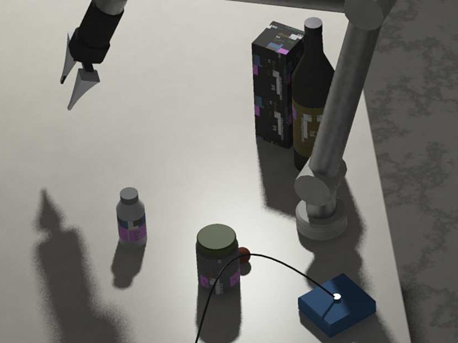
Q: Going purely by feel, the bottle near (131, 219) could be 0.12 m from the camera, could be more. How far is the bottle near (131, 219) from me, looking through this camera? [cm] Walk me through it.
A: Real size ≈ 4.6 cm
Edge pixels: (117, 219), (144, 216)
Apparent size = √((144 - 117)² + (219 - 216)²) = 27 px
Focal length ≈ 2210 px
Depth = focal length · real size / apparent size = 2210 · 4.6 / 27 = 376.5 cm
